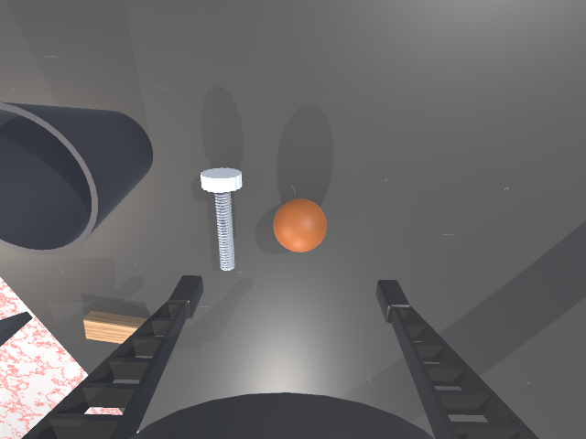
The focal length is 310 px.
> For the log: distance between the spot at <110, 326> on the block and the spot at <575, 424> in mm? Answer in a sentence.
From the spot at <110, 326> on the block to the spot at <575, 424> it is 499 mm.
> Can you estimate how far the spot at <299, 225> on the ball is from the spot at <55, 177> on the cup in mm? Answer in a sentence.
From the spot at <55, 177> on the cup to the spot at <299, 225> on the ball it is 166 mm.
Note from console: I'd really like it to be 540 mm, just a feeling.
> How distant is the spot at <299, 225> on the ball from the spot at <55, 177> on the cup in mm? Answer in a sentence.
Taking depth into account, the spot at <55, 177> on the cup and the spot at <299, 225> on the ball are 166 mm apart.
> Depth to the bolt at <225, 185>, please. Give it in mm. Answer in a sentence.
The bolt at <225, 185> is at a depth of 215 mm.
